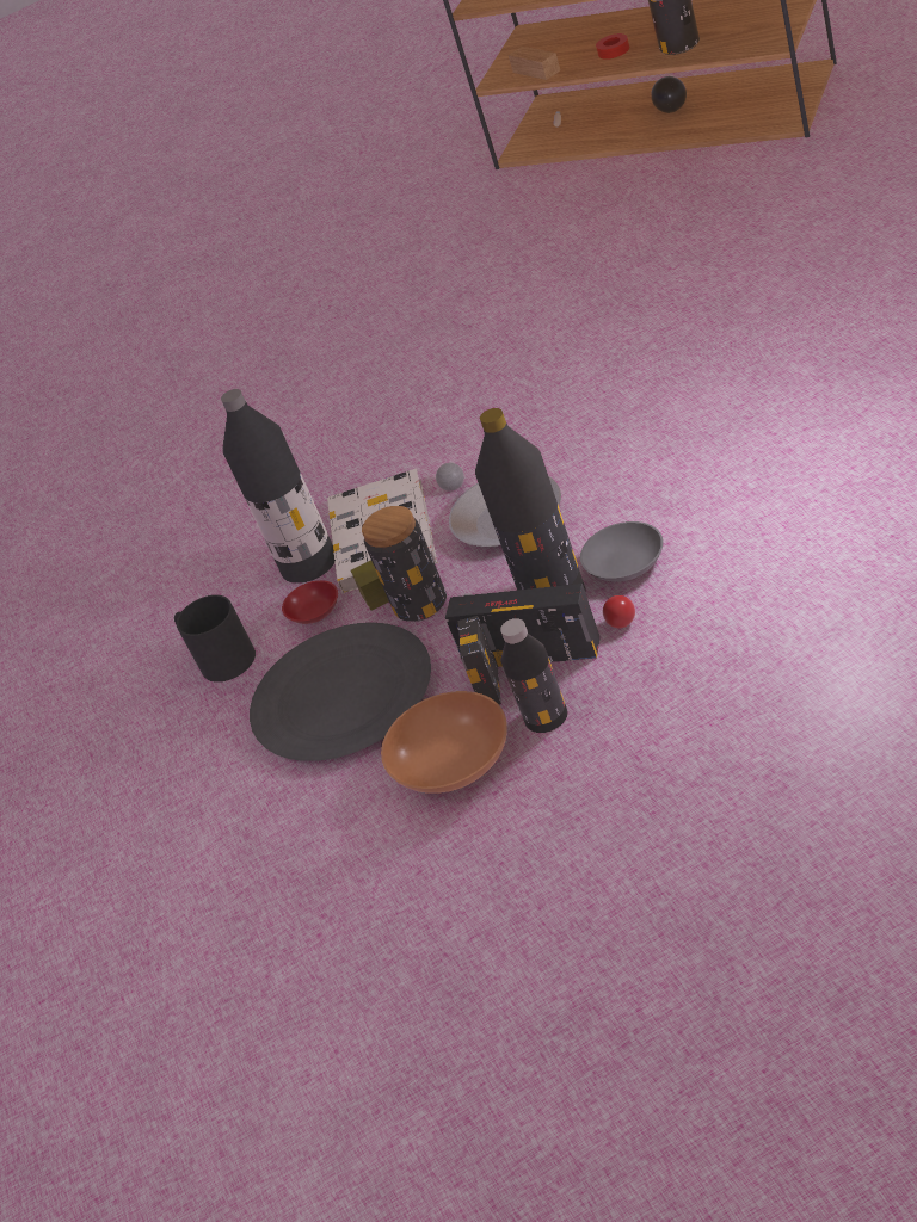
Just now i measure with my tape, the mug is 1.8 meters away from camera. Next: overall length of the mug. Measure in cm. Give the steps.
Depth ≈ 180.0 cm (your figure)
Endpoints: (195, 600), (236, 676)
Size in the image = √((236 − 195)² + (676 − 600)²) = 86 px
Focal length ≈ 1720 px
True size = depth × size in the image / focal length = 180.0 × 86 / 1720 = 9.0 cm
